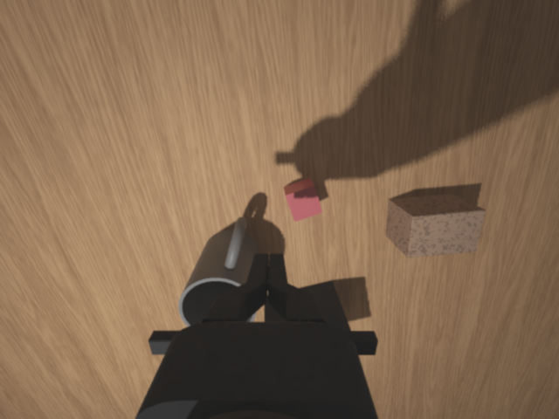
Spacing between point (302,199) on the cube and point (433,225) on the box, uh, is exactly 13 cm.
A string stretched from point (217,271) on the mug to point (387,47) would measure 25.8 cm.
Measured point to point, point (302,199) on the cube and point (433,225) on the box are 13 cm apart.
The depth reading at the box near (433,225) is 24.1 cm.
